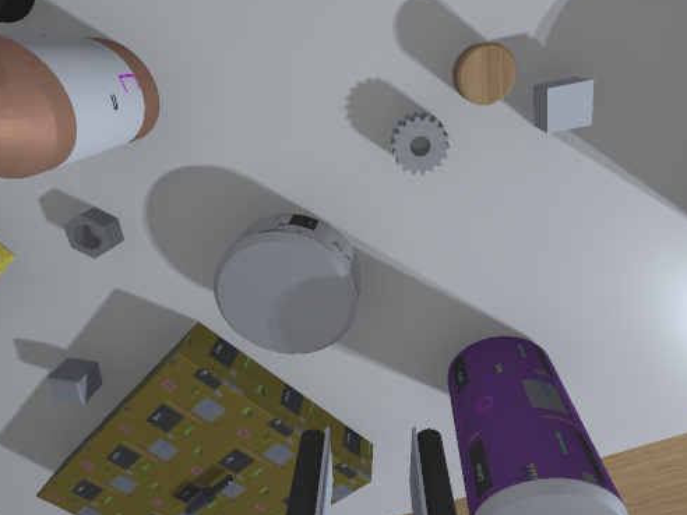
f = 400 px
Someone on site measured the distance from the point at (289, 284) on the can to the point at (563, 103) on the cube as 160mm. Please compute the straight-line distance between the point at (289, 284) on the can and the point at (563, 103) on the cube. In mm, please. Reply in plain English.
Between the point at (289, 284) on the can and the point at (563, 103) on the cube, the distance is 160mm.
